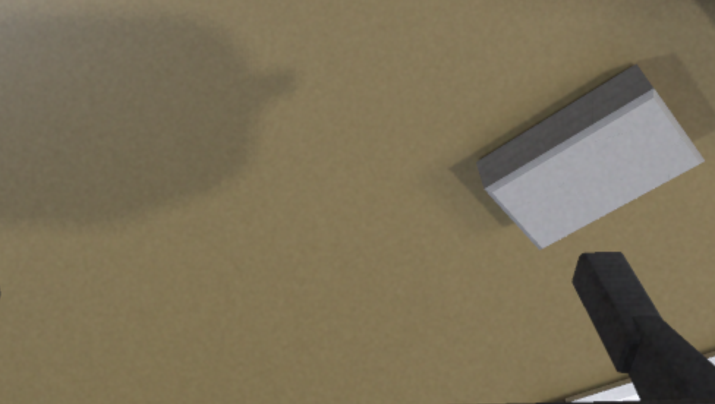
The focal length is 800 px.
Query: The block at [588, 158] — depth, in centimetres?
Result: 23
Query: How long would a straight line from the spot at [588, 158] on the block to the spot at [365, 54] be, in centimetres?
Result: 6.8
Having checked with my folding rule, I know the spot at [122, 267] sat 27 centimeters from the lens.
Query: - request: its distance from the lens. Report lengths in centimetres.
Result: 27
